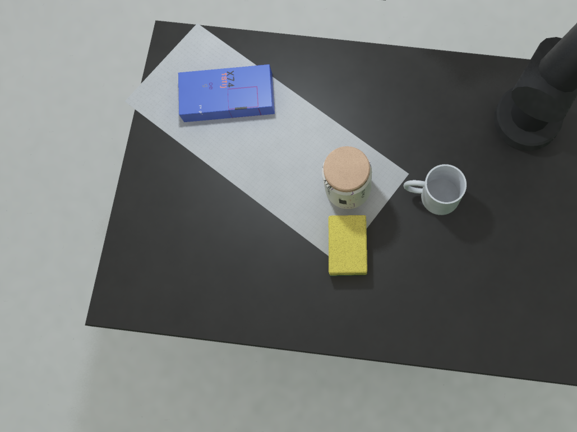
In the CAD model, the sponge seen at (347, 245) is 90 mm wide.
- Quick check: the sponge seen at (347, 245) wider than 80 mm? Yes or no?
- yes
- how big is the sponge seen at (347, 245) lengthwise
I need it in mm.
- roughly 145 mm
